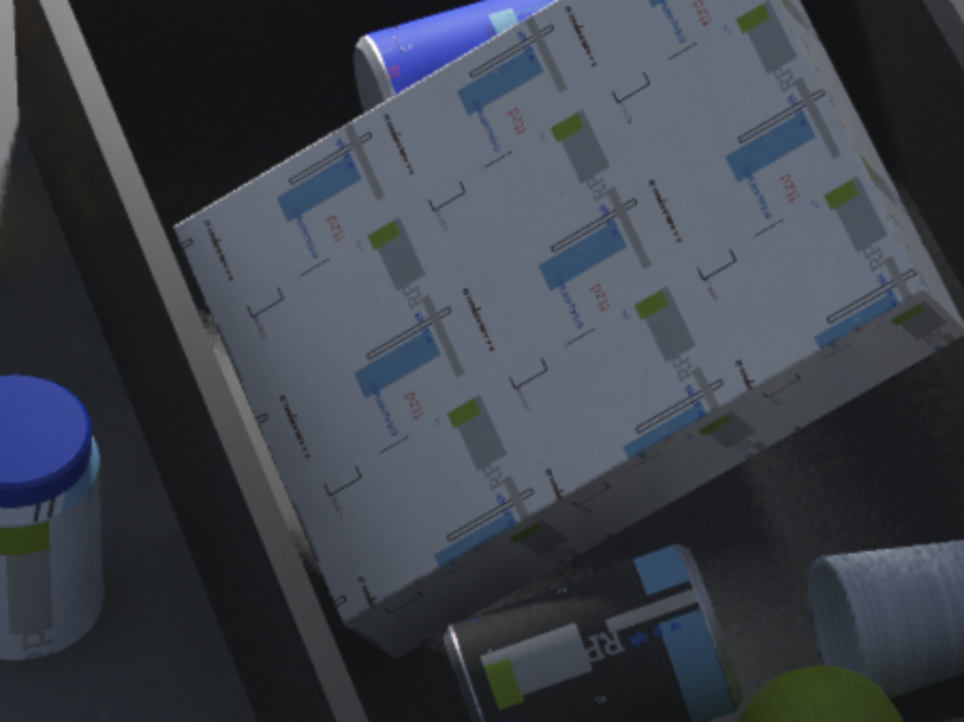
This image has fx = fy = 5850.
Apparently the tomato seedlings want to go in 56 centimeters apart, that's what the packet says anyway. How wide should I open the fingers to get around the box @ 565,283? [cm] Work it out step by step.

Depth ≈ 250.5 cm
Endpoints: (267, 447), (855, 111)
Apparent size = √((855 − 267)² + (447 − 111)²) = 677 px
Physical size = depth × apparent size ÷ focal length = 250.5 × 677 ÷ 5850 = 29.0 cm
